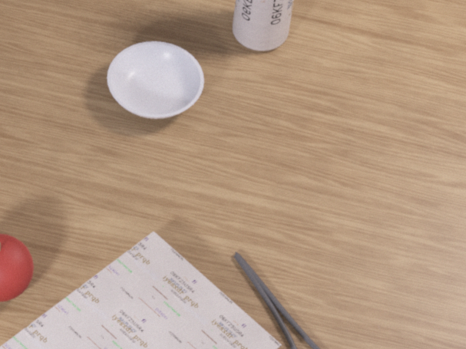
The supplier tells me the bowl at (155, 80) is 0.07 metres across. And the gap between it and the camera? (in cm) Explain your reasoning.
Physical span ≈ 7.0 cm (given)
Endpoints: (107, 80), (203, 80)
Apparent span = 203 - 107 = 96 px
Focal length ≈ 2430 px
Depth = focal length * physical span / apparent span = 2430 * 7.0 / 96 = 177.2 cm
